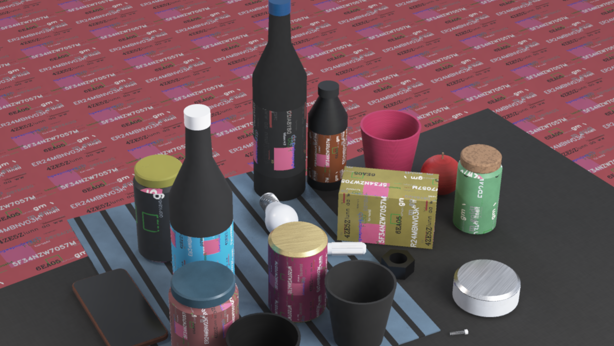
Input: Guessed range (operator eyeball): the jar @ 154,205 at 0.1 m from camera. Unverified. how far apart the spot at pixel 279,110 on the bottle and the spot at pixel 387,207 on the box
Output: About 0.2 m, straight-line.
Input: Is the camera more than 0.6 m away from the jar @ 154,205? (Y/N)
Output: Y.
